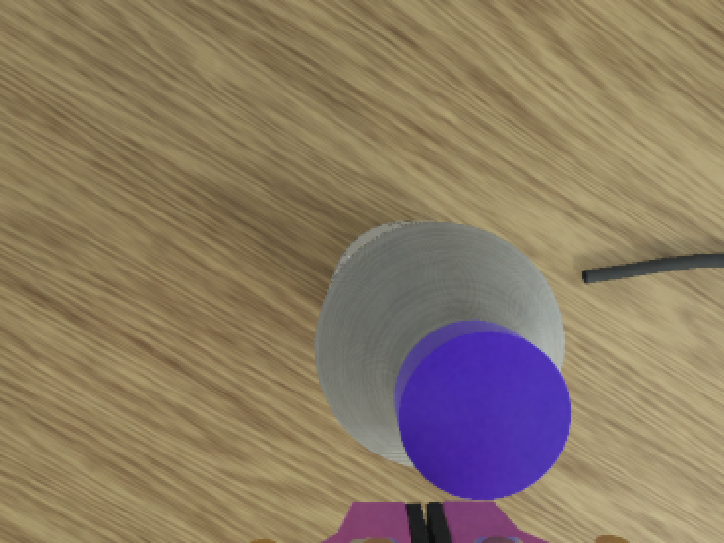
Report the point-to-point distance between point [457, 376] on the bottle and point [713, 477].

roughly 27.5cm

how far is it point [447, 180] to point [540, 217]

roughly 4.8cm

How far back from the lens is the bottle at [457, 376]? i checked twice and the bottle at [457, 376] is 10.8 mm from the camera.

It looks closer to 10.8cm, so I'd double-check that 10.8 mm.

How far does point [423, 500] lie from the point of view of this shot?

roughly 31.2cm

